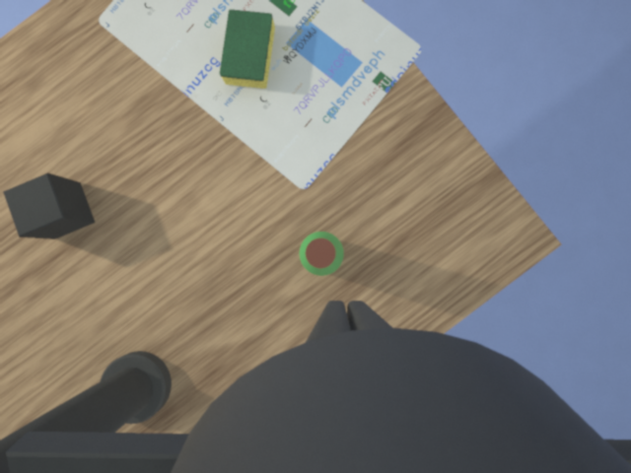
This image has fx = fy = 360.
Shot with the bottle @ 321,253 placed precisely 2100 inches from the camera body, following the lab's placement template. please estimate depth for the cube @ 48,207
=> 17.7 inches.
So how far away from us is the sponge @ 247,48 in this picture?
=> 19.1 inches.
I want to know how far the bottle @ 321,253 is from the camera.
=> That 2100 inches doesn't fit this picture. I'd estimate 14 inches.
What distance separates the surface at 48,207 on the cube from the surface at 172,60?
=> 10.2 inches.
